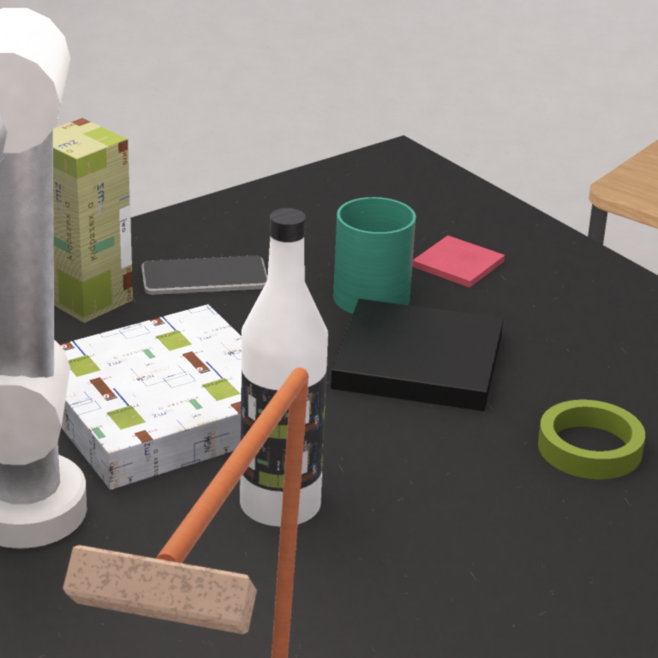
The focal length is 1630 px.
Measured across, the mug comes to 0.08 meters.
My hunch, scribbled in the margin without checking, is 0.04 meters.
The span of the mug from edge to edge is 0.08 meters.
